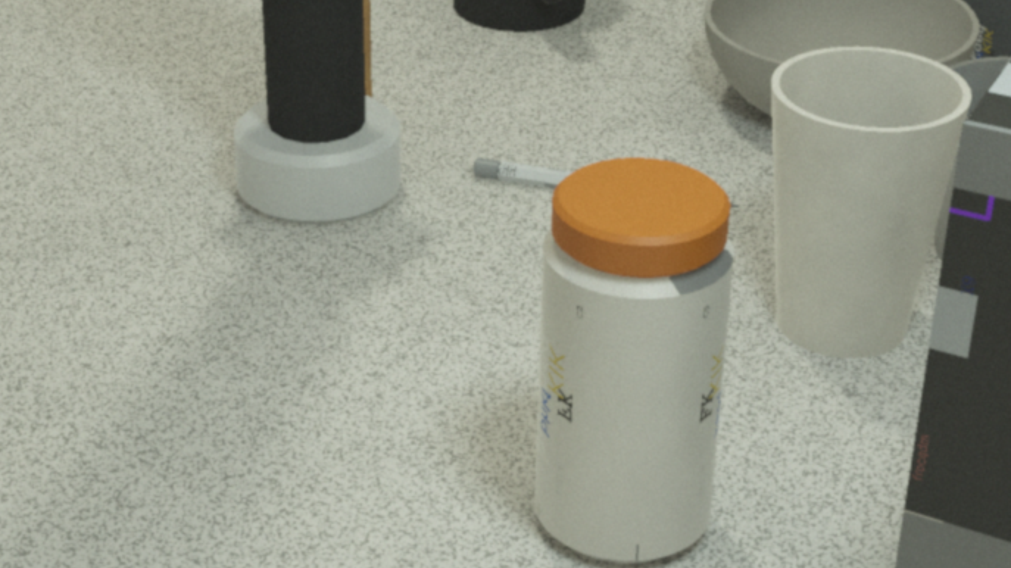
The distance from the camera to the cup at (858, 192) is 75.7 cm.
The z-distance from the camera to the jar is 64.8 cm.
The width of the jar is 6 cm.
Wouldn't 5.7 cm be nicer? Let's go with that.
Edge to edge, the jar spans 6 cm.
